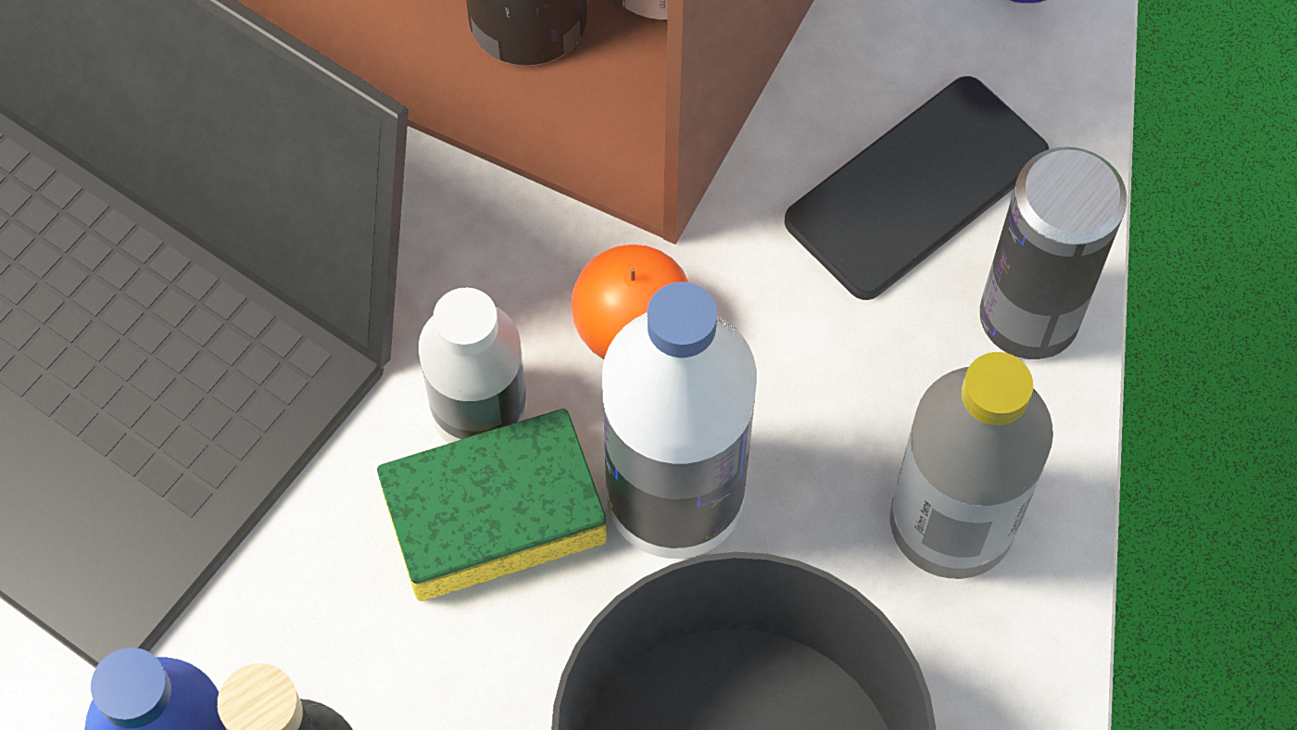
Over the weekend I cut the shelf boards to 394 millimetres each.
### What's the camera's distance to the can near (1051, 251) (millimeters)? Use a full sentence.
The camera sees the can near (1051, 251) at a depth of 1068 millimetres.

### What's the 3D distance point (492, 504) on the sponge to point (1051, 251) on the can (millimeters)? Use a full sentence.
Taking depth into account, point (492, 504) on the sponge and point (1051, 251) on the can are 297 millimetres apart.

